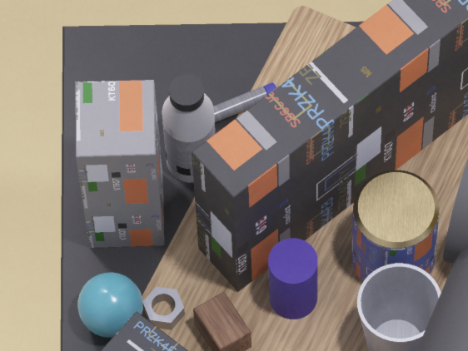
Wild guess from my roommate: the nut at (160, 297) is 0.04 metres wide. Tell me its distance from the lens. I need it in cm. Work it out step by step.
Actual span ≈ 3.6 cm
Edge pixels: (149, 293), (179, 320)
Apparent span = √((179 - 149)² + (320 - 293)²) = 40 px
Focal length ≈ 3400 px
Depth = focal length × actual span / apparent span = 3400 × 3.6 / 40 = 306.0 cm
